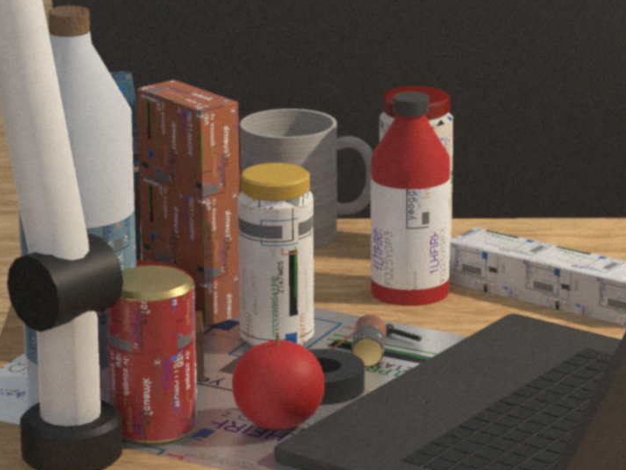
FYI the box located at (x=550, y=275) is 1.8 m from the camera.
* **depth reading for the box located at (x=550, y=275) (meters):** 1.8
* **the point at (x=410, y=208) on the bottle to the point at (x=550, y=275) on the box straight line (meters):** 0.1
